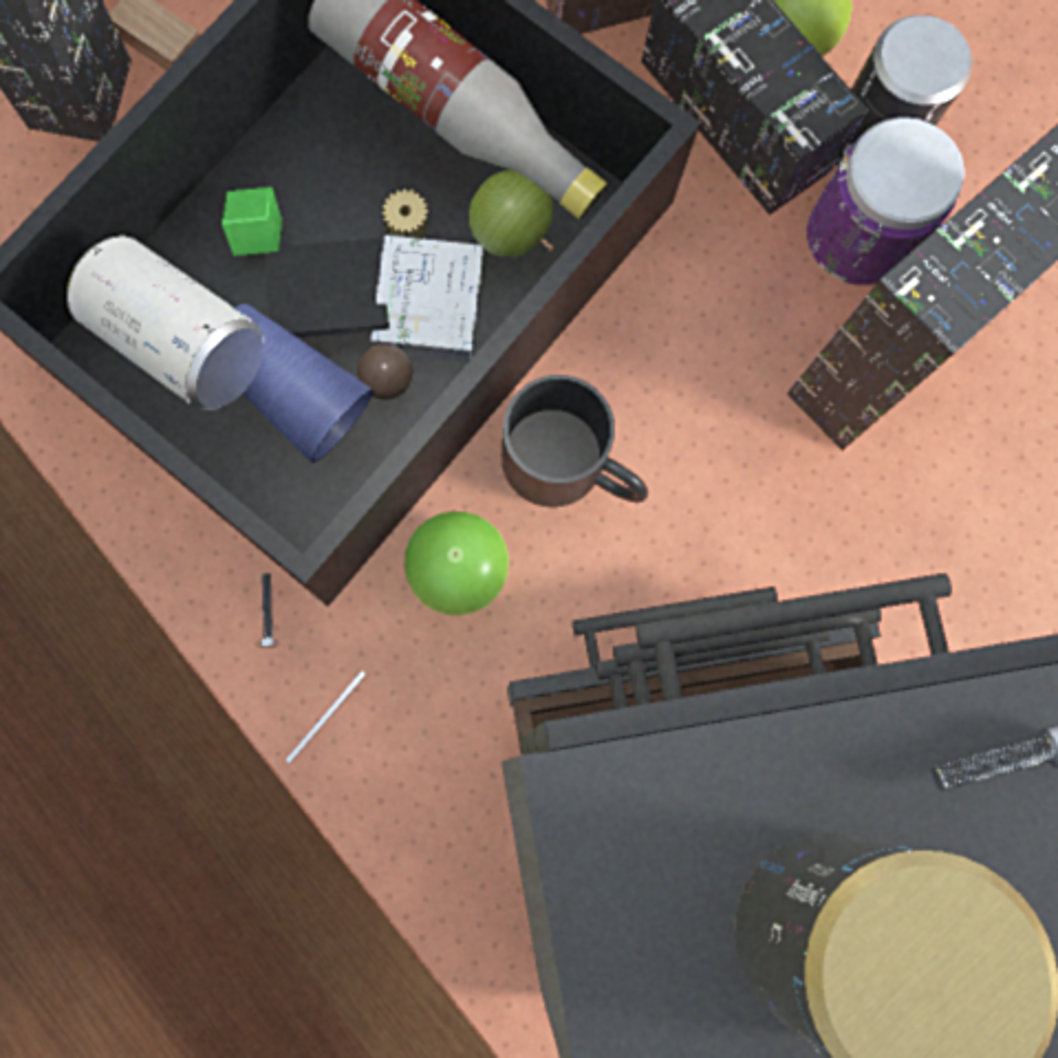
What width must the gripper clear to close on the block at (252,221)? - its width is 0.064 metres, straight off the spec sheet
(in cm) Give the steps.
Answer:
Actual size = 6.4 cm (from the question)
Answer: 6.4 cm
